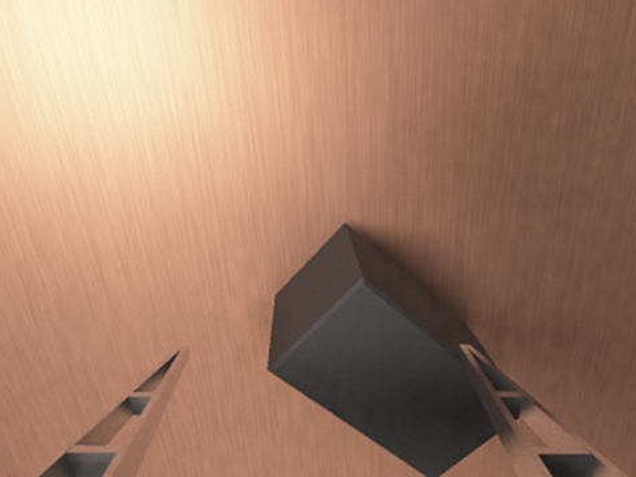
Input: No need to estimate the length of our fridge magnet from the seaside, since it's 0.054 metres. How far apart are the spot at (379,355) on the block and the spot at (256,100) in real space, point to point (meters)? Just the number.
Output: 0.115
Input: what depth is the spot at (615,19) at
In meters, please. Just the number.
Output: 0.164
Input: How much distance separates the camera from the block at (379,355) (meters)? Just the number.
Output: 0.148
